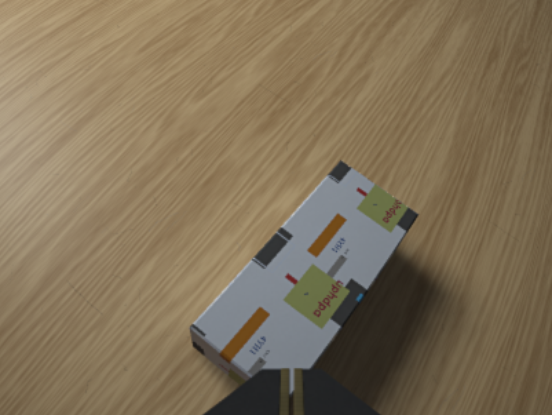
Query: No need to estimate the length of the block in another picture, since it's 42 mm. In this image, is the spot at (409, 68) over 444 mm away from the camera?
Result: no
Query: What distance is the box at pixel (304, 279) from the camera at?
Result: about 164 mm
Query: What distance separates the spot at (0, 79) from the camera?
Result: about 235 mm
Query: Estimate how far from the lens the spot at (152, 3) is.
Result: about 286 mm
